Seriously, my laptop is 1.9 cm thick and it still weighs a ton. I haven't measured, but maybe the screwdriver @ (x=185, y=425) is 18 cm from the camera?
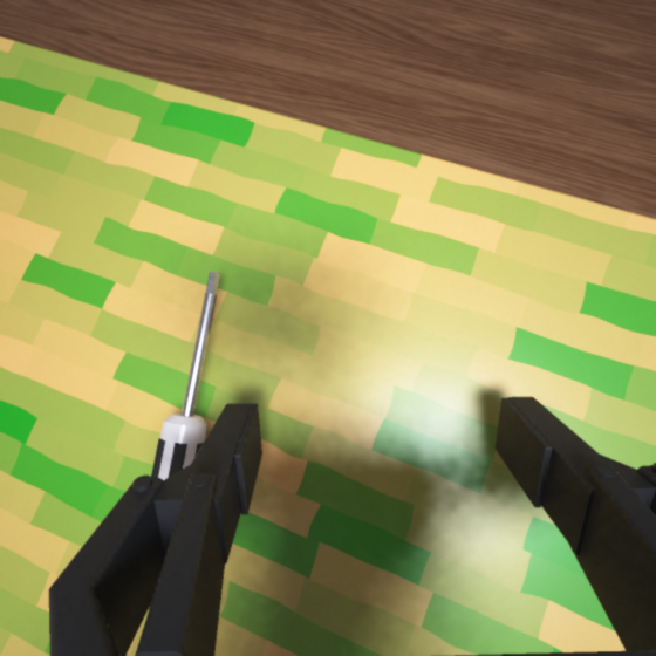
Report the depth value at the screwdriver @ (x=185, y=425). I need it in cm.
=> 15.6
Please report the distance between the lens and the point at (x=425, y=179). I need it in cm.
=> 18.2
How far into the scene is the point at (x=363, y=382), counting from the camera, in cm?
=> 17
